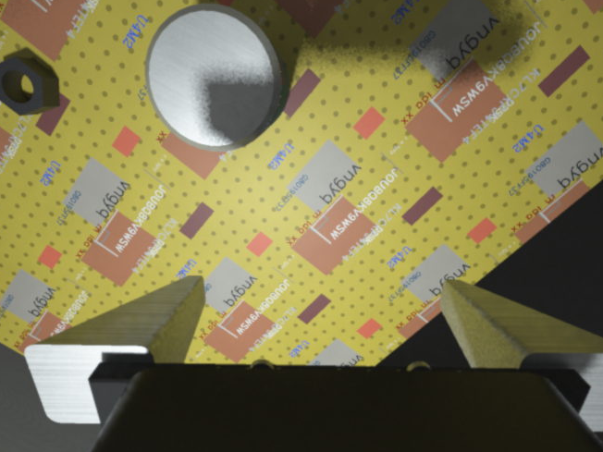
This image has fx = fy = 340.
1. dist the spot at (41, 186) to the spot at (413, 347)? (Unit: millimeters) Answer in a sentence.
That's roughly 649 millimeters.
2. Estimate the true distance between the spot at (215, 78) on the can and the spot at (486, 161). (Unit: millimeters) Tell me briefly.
Estimated: 244 millimeters.
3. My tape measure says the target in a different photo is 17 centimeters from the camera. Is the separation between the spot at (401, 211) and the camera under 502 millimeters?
Yes
